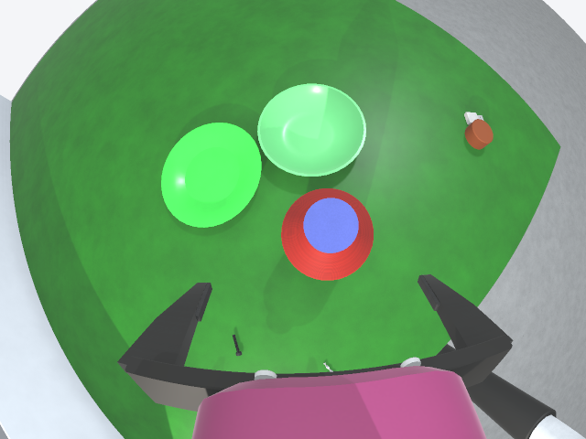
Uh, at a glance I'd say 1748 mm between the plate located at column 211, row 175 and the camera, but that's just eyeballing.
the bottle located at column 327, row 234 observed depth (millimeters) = 134
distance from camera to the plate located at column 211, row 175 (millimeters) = 313
